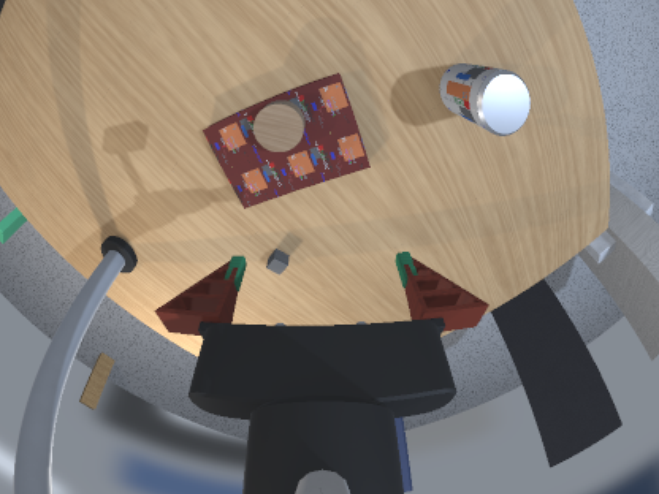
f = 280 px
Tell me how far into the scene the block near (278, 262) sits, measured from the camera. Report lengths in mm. Roughly 450 millimetres.
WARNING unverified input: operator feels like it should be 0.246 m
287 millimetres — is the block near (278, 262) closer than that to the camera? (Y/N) N.
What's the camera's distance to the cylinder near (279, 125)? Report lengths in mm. Roughly 290 millimetres.
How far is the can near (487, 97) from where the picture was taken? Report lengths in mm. Roughly 214 millimetres.
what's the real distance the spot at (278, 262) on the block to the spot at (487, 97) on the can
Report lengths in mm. Roughly 380 millimetres.
